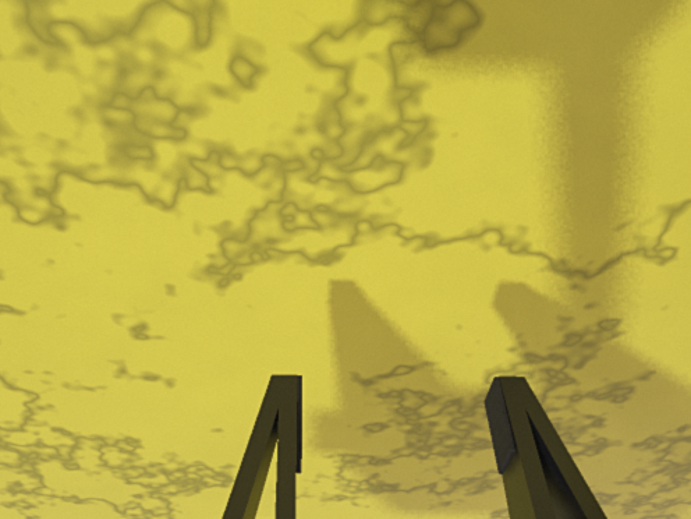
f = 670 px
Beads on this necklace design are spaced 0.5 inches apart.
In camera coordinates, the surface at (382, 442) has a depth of 9.3 inches.
